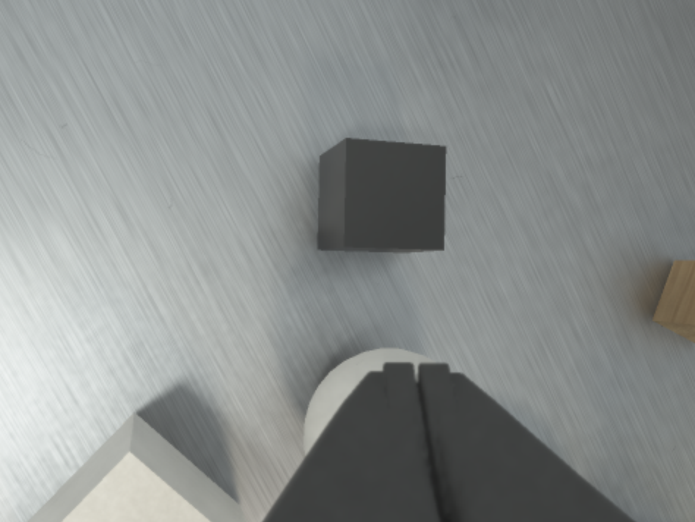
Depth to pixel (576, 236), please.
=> ~10.6 inches
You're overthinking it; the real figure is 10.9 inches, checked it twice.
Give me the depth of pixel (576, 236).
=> 10.9 inches
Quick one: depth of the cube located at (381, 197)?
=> ~8.4 inches
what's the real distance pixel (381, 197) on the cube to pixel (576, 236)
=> ~4.2 inches
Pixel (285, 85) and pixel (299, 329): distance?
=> ~3.5 inches
